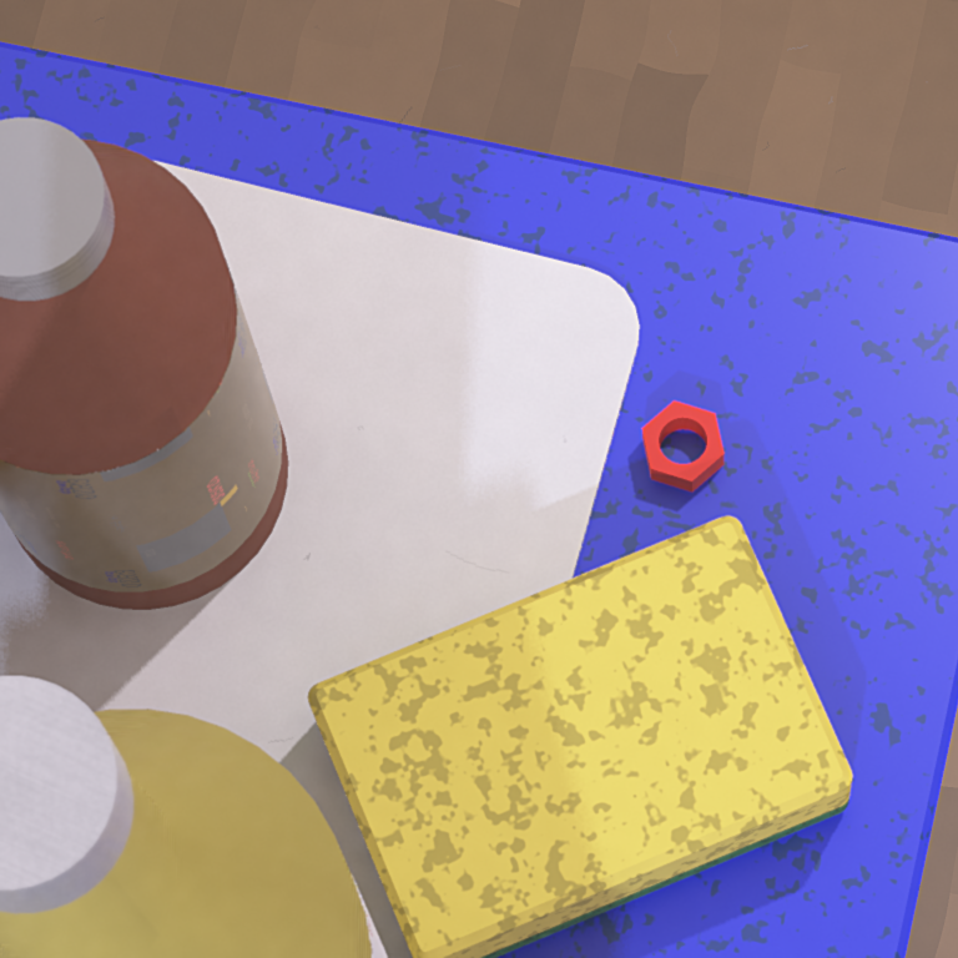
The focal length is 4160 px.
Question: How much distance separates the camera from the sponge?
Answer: 33.5 in

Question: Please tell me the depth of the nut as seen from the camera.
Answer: 35.2 in

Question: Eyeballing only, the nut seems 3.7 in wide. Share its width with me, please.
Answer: 0.6 in

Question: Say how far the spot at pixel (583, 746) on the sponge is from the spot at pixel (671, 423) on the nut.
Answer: 3.2 in

